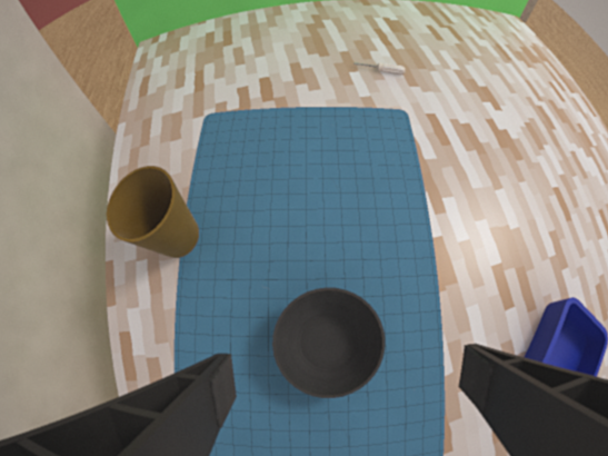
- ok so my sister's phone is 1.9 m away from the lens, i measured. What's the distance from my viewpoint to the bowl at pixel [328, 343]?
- 0.311 m
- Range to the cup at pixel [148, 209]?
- 0.333 m
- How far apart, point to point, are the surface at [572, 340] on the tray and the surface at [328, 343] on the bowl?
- 0.364 m
